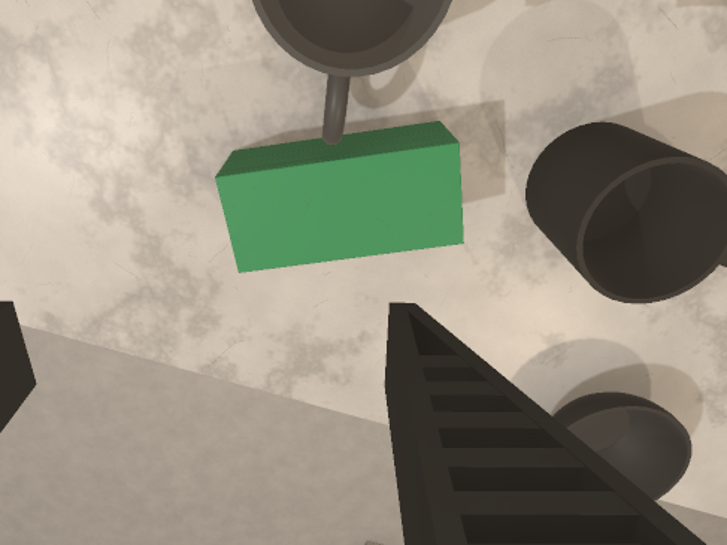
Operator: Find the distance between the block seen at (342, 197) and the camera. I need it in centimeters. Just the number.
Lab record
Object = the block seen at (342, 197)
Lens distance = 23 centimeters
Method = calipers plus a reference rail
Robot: 23
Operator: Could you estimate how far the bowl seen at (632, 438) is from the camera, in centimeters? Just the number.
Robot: 35.4
